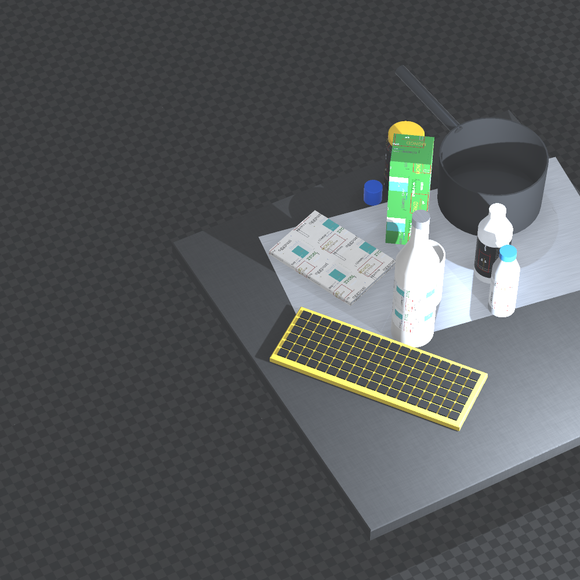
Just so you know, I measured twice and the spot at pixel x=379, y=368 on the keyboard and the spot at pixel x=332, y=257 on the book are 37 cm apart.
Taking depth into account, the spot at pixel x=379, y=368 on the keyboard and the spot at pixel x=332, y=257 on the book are 37 cm apart.
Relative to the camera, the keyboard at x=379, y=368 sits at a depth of 536 cm.
